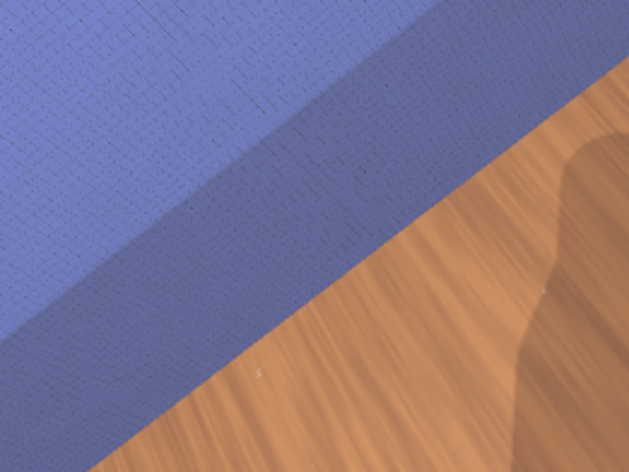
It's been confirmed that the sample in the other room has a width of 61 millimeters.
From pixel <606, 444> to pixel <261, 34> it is 468 millimeters.
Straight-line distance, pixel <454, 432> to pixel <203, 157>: 464 millimeters.
